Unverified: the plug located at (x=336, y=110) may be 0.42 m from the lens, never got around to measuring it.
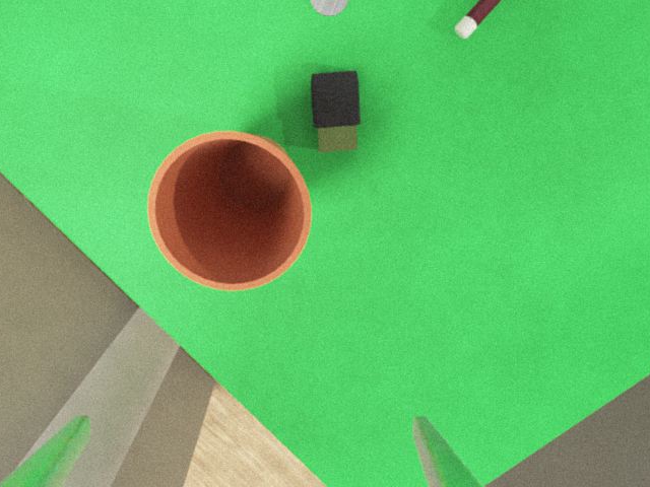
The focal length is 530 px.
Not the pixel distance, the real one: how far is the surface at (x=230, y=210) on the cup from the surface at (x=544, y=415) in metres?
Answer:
~0.26 meters.
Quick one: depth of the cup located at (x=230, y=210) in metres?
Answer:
~0.303 meters.
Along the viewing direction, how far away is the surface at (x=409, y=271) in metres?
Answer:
~0.341 meters.
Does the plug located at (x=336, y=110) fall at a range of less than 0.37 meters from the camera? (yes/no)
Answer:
Yes.
